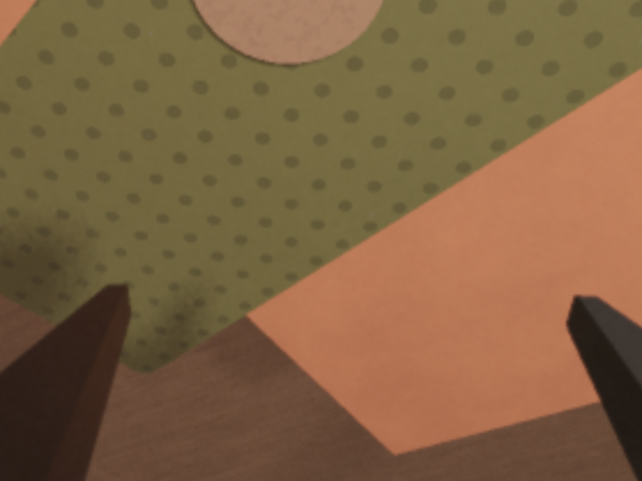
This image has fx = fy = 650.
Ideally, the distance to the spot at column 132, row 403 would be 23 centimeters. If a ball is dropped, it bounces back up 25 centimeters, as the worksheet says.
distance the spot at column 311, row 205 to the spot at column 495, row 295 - 13.3 centimeters
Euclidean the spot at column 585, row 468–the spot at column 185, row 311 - 166.7 centimeters
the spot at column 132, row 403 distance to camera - 167.7 centimeters
